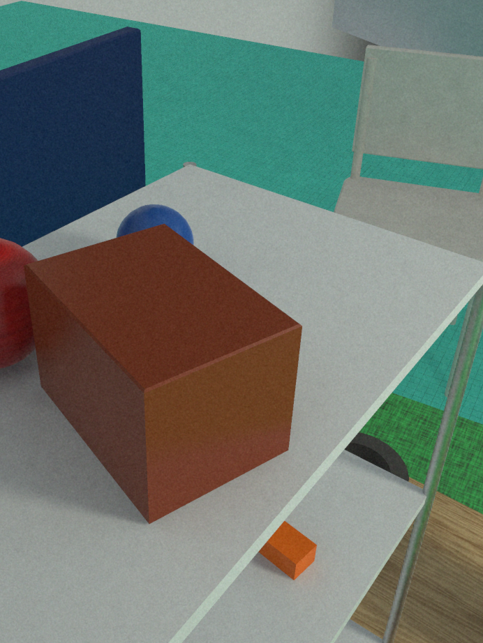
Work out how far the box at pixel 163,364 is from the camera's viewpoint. Approximately 230 millimetres.
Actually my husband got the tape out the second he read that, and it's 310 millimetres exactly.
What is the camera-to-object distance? 310 millimetres.
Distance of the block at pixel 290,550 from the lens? Approximately 611 millimetres.
